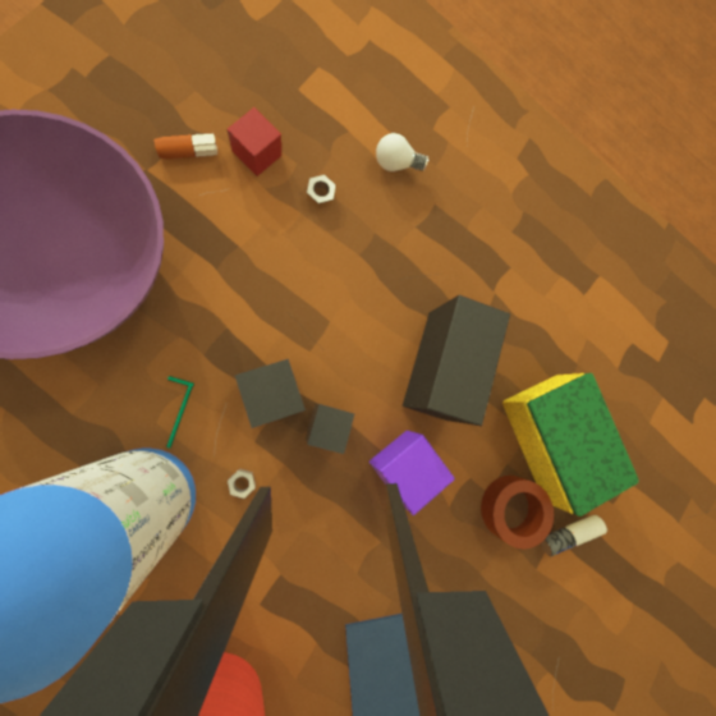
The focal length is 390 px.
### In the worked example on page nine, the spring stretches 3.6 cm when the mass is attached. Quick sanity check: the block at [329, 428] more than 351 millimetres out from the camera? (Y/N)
N

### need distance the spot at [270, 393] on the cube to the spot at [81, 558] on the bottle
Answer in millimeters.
around 128 millimetres

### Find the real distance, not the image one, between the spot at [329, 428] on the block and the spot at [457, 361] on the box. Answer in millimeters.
around 92 millimetres

